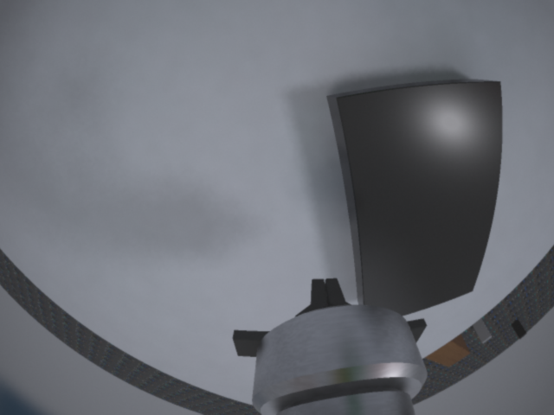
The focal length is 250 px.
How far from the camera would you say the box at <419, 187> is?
Maybe 15.2 centimetres.
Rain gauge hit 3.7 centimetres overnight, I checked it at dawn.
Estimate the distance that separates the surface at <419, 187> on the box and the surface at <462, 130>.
That's roughly 5.3 centimetres.
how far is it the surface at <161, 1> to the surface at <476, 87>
They're about 24 centimetres apart.
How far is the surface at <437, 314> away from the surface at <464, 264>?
About 14.2 centimetres, straight-line.
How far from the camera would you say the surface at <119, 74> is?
Its depth is about 15.4 centimetres.
